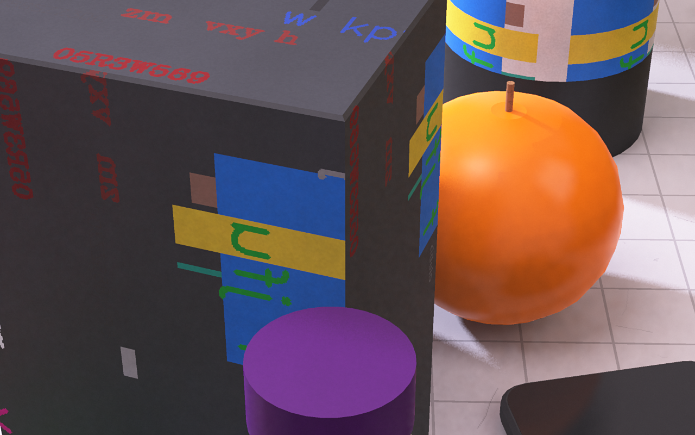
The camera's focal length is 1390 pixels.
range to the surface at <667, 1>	69.8 cm.
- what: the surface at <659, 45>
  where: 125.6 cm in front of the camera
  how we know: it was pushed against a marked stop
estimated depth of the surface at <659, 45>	125.6 cm.
